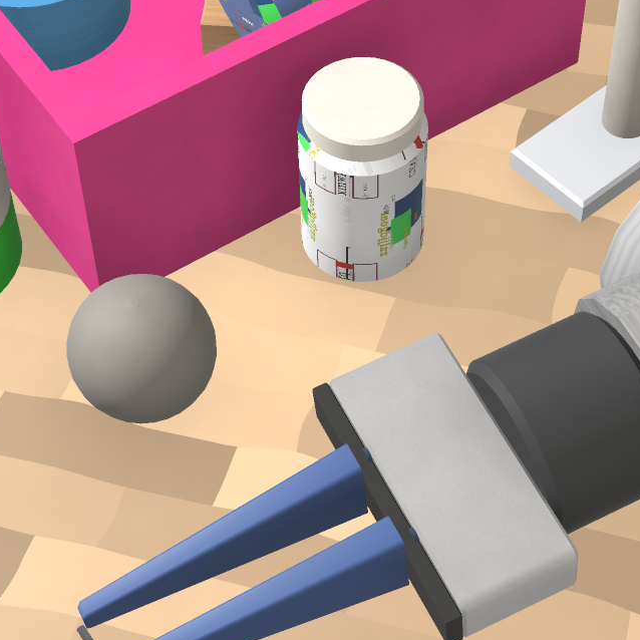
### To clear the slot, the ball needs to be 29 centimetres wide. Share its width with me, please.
7 centimetres

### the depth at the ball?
84 centimetres

